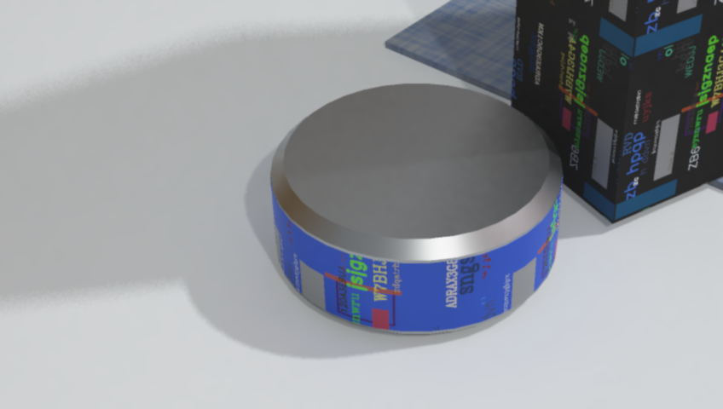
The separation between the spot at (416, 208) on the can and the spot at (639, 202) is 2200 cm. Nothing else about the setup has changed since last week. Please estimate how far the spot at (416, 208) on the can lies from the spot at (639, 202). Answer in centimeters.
About 8.3 cm, going by the photo. Is 2200 cm a typo?
